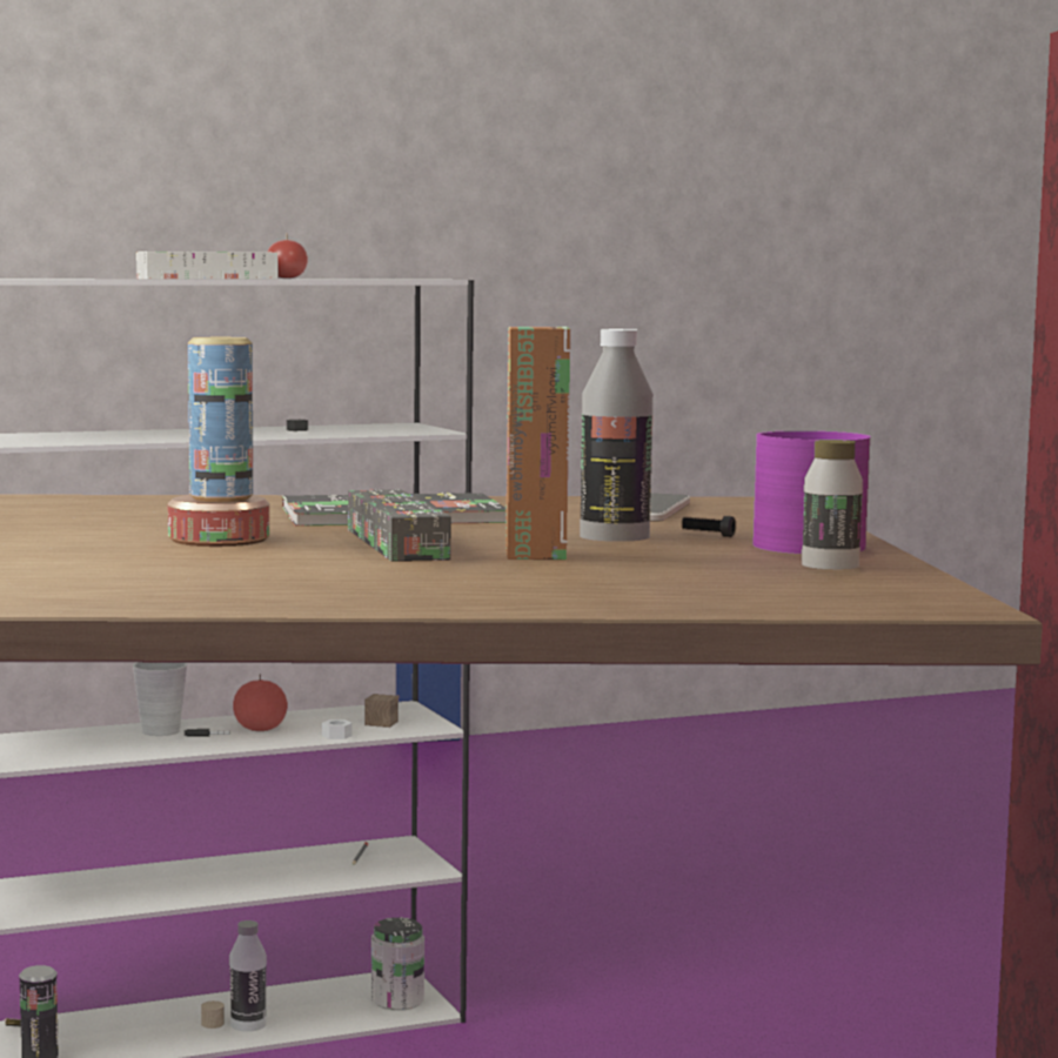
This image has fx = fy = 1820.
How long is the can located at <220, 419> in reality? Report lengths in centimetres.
approximately 13 centimeters
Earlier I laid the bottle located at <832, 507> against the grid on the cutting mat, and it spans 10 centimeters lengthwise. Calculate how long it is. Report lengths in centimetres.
10 centimeters
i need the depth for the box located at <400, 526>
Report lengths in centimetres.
approximately 145 centimeters
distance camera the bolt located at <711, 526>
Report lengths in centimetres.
approximately 159 centimeters
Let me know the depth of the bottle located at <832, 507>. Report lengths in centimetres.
approximately 141 centimeters
